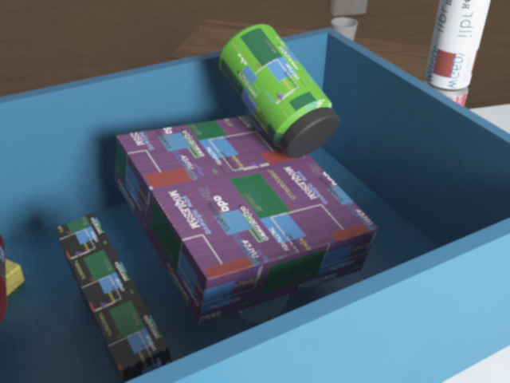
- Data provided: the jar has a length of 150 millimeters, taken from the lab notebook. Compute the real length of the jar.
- 150 millimeters
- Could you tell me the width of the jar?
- 70 millimeters
